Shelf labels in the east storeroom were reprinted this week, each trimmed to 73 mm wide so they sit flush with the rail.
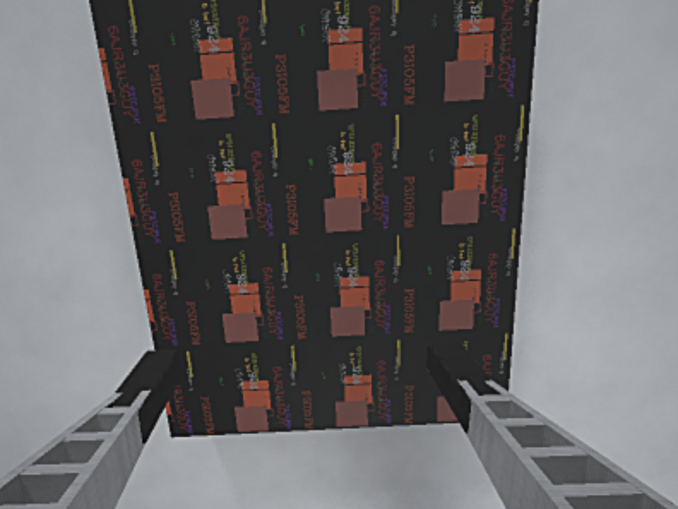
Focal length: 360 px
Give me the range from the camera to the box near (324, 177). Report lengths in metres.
0.188
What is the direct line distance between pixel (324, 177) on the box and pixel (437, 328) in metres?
0.108
